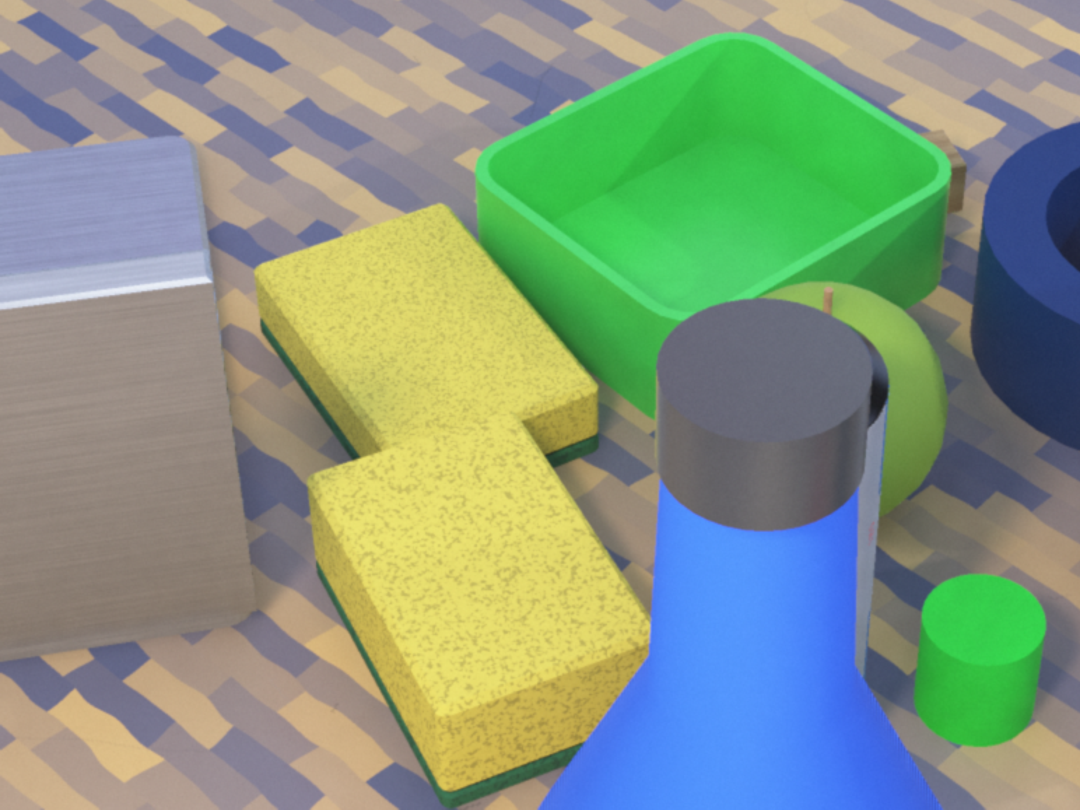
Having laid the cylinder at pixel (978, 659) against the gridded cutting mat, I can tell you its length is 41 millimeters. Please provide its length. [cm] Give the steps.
Physical span: about 4.1 cm (from the question)
No estimate is needed, so the answer is 4.1 cm.
